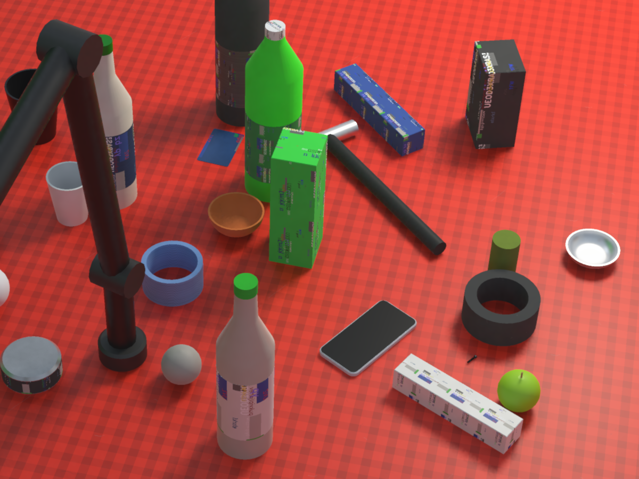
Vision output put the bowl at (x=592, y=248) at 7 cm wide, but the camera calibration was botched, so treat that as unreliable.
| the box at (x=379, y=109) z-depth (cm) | 262 |
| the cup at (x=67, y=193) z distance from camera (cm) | 238 |
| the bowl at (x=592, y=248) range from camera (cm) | 244 |
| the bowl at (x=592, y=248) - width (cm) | 8 |
